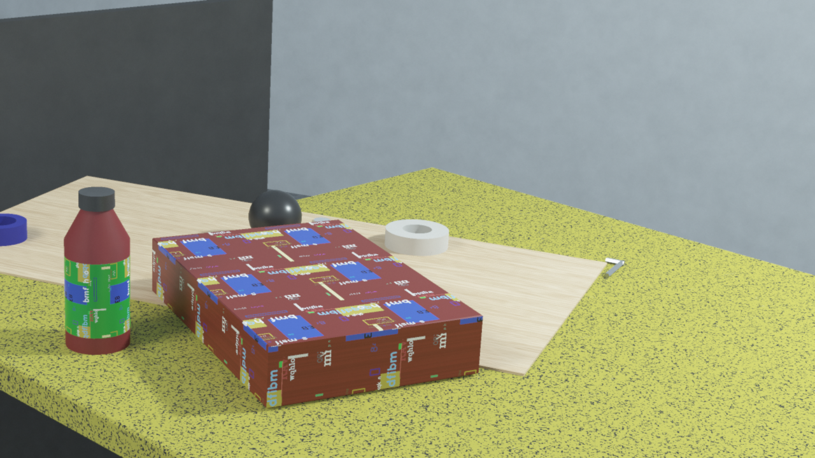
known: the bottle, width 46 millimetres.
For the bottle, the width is 46 millimetres.
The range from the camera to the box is 985 millimetres.
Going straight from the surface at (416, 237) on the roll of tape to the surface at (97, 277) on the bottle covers 353 millimetres.
